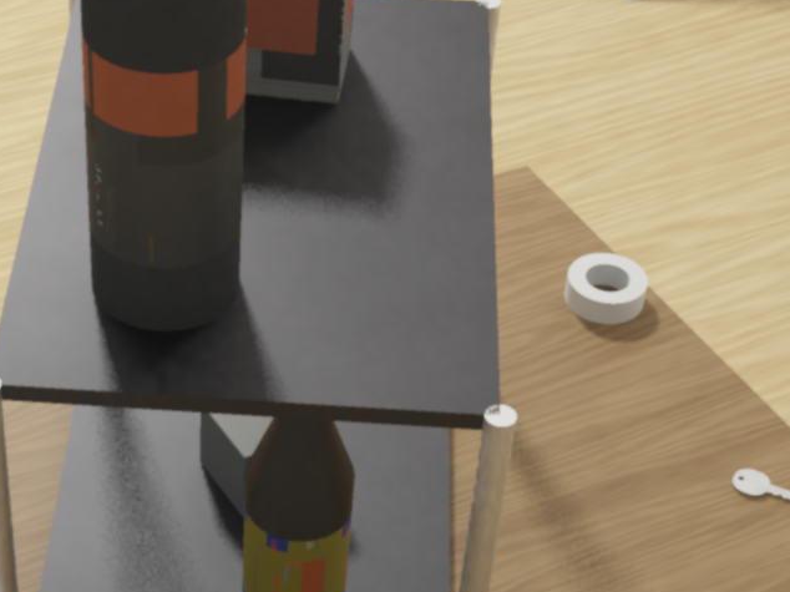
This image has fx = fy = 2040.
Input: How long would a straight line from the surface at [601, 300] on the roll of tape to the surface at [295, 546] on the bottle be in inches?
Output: 16.6
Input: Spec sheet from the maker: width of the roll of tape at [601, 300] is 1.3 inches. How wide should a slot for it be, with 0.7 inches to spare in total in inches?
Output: 2
